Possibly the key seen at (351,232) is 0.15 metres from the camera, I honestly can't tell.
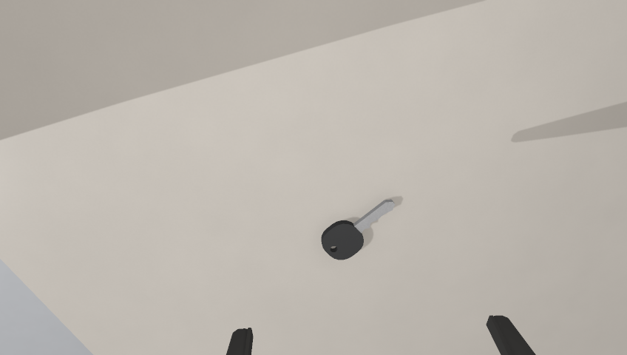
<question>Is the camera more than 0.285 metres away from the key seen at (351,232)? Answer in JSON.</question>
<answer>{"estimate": false}</answer>
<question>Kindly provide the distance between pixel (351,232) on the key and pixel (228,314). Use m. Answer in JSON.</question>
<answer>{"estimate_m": 0.089}</answer>
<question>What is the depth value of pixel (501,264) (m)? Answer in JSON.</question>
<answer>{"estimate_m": 0.213}</answer>
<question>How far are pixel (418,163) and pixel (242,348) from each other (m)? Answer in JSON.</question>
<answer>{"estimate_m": 0.122}</answer>
